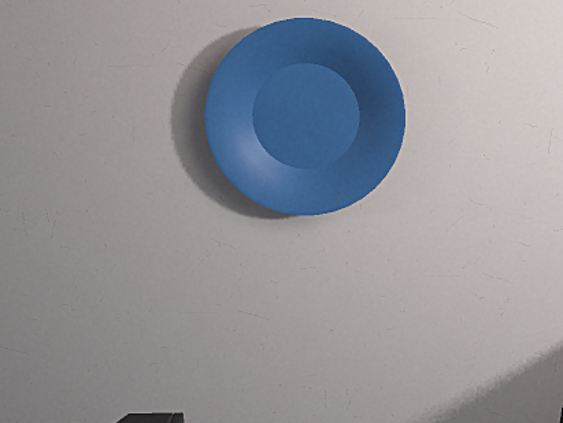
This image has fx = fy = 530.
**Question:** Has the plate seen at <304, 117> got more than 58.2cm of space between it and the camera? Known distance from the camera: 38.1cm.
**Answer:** no

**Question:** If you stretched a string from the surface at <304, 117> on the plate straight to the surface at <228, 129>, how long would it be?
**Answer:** Straight line: 5.6cm.

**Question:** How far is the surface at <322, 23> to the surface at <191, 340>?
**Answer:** 28.2cm

